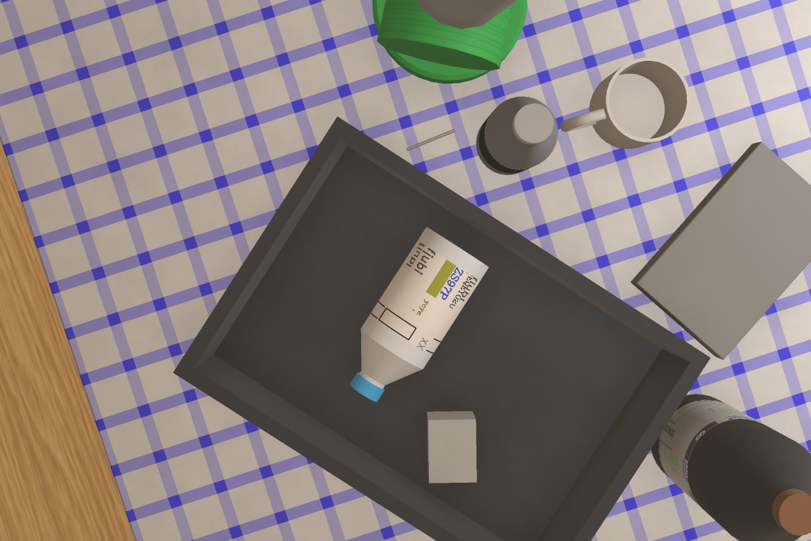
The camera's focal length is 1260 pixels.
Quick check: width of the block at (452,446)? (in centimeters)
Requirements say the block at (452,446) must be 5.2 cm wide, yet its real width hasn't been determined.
4.4 cm
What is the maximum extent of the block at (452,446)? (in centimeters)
6.5 cm
